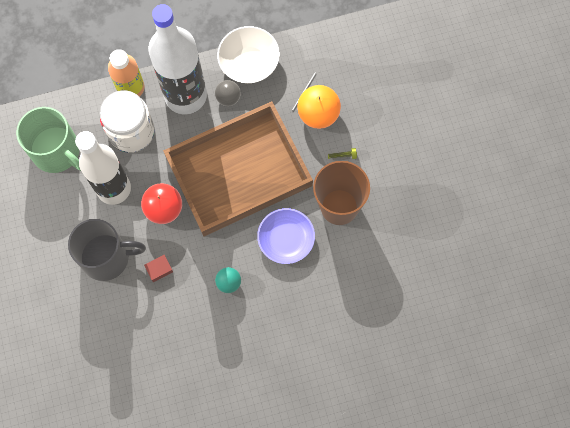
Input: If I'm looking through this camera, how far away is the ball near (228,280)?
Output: Approx. 1.63 meters
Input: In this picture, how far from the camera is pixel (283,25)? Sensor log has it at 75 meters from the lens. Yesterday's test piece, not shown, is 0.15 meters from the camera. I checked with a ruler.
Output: 75 meters can't be right. It looks like about 2.79 meters.
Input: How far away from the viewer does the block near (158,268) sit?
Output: Approx. 1.66 meters
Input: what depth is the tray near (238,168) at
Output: Approx. 1.72 meters
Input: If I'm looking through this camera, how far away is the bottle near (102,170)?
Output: Approx. 1.57 meters
